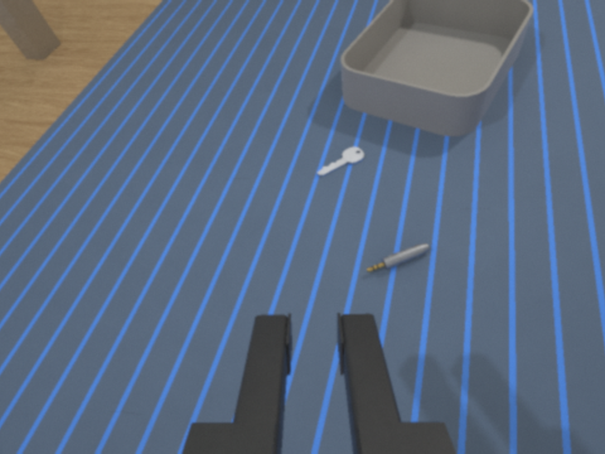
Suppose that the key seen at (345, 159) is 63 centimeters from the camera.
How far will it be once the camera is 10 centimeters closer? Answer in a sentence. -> It works out to 53 centimeters.
